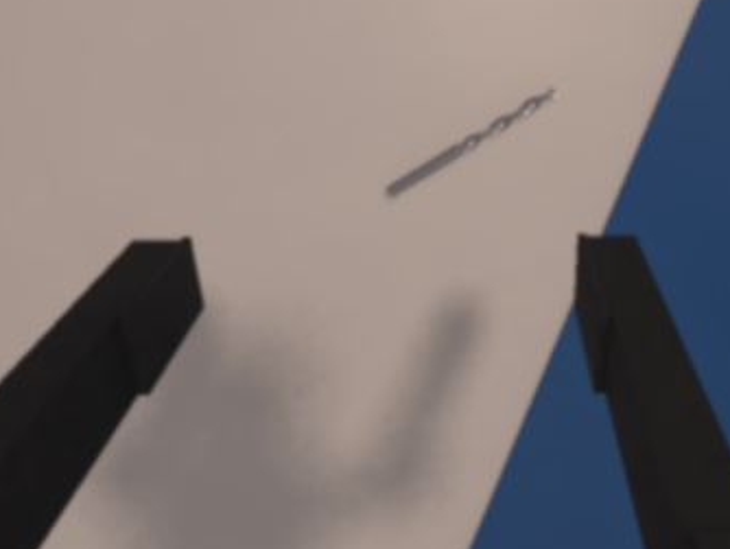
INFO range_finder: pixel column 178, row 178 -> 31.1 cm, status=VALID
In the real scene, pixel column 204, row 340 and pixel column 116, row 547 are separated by 14.8 cm, point to point.
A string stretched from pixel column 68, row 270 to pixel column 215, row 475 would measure 12.7 cm.
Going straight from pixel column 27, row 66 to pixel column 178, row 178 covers 7.4 cm.
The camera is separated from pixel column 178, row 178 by 31.1 cm.
